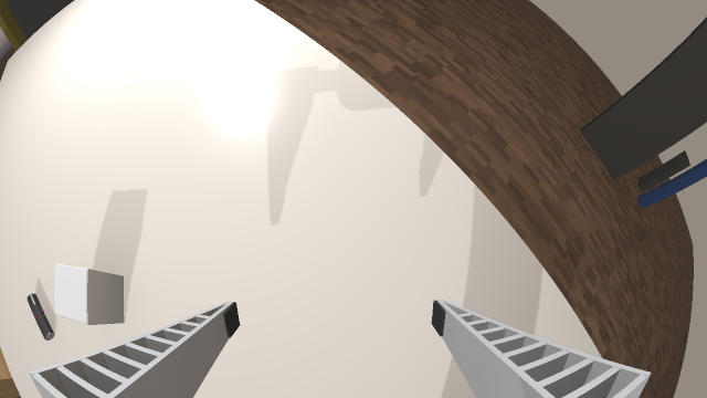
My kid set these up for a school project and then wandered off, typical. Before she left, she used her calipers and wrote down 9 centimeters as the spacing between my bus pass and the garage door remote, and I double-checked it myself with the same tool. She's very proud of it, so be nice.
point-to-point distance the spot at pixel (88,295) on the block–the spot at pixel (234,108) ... 20 centimeters.
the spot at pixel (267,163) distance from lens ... 21 centimeters.
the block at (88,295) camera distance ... 11 centimeters.
